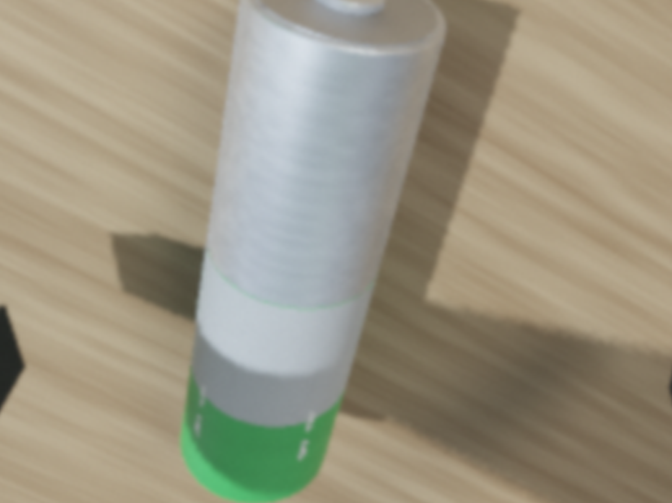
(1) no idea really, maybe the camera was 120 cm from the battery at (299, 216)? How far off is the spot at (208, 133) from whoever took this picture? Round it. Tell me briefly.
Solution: It's roughly 11 cm from the lens.
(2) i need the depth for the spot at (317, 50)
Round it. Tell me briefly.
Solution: Approximately 8 cm.
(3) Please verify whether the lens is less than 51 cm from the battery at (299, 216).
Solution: yep
